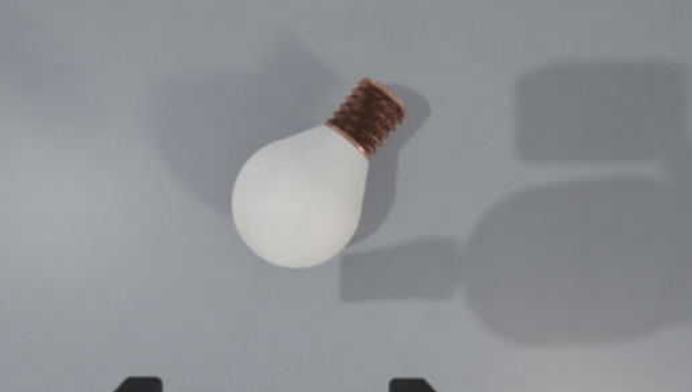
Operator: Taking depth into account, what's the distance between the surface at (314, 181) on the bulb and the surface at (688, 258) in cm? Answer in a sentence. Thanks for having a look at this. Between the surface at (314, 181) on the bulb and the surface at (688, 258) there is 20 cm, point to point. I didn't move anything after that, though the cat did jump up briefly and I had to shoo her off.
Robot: The distance from the surface at (314, 181) on the bulb to the surface at (688, 258) is 20 centimeters.
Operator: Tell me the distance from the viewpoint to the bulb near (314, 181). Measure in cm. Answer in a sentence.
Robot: The distance from the camera to the bulb near (314, 181) is 15.4 centimeters.
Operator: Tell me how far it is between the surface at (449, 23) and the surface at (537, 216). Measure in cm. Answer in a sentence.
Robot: As the crow flies, the surface at (449, 23) to the surface at (537, 216) is 10 centimeters.
